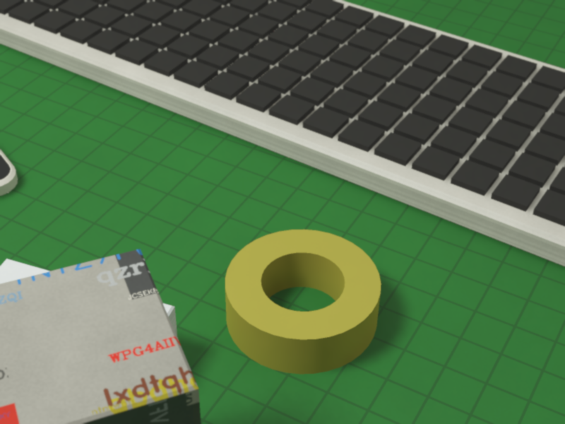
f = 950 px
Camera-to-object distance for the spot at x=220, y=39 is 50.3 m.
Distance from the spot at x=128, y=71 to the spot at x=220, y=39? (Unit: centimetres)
around 5.4 cm
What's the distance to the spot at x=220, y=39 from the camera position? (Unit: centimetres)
50.3 m can't be right. It looks like about 50.3 cm.
